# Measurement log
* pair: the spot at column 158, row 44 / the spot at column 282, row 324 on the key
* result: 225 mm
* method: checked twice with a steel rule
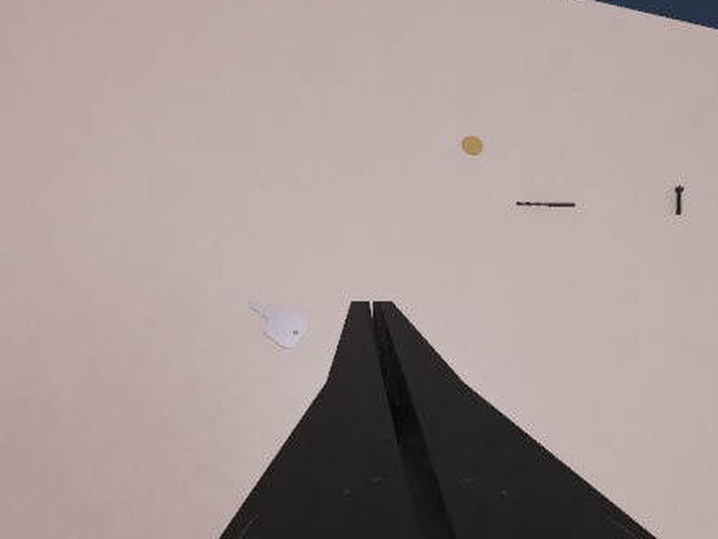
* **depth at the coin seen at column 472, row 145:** 387 mm
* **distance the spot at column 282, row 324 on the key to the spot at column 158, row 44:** 225 mm
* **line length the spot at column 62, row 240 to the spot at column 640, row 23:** 483 mm
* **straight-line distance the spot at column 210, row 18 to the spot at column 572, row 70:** 284 mm
